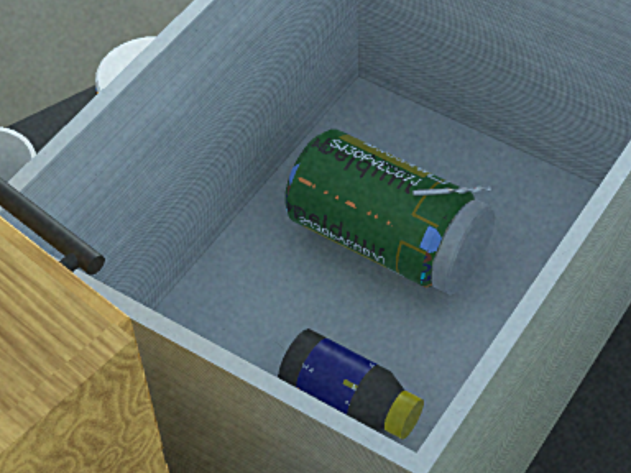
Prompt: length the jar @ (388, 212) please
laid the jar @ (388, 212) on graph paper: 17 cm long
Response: 17 cm

